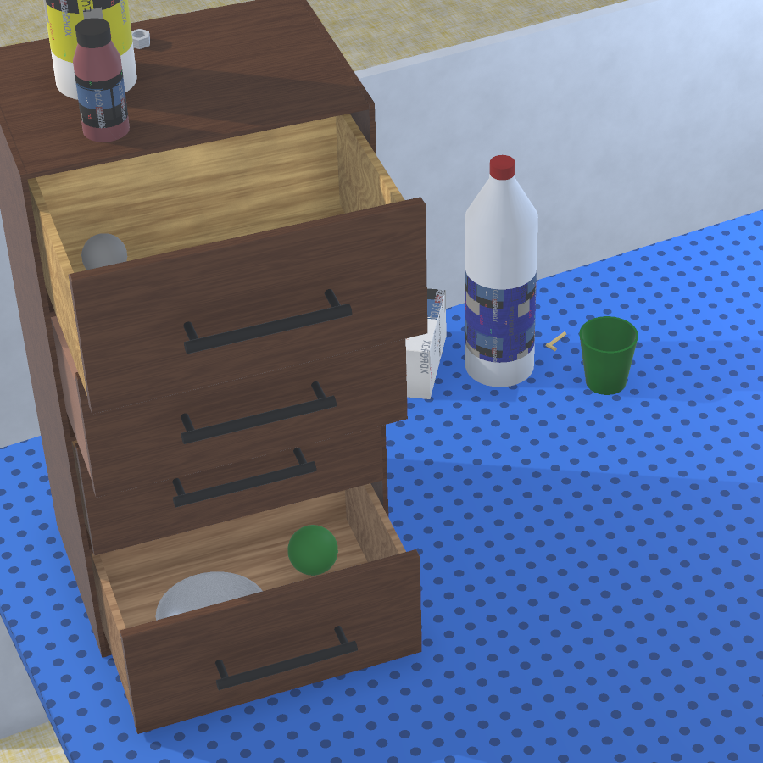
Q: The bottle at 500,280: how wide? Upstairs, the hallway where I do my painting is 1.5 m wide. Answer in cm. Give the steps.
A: Distance ≈ 246.7 cm
Edges: (465, 271), (536, 271)
Size in the image = 536 − 465 = 71 px
Focal length ≈ 2020 px
Physical size = distance × size in the image ÷ focal length = 246.7 × 71 ÷ 2020 = 8.7 cm
